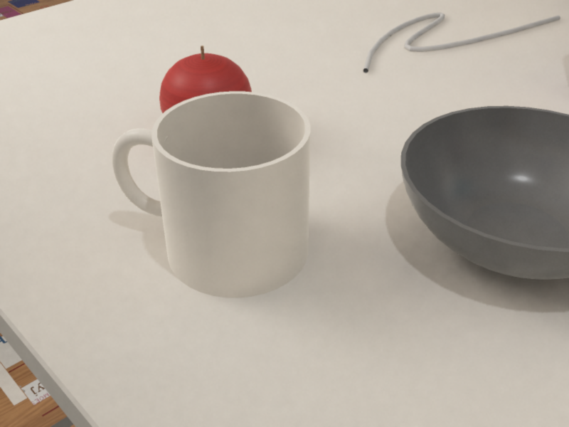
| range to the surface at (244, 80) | 553 mm |
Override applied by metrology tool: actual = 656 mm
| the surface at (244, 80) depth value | 656 mm |
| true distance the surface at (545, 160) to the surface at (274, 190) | 266 mm |
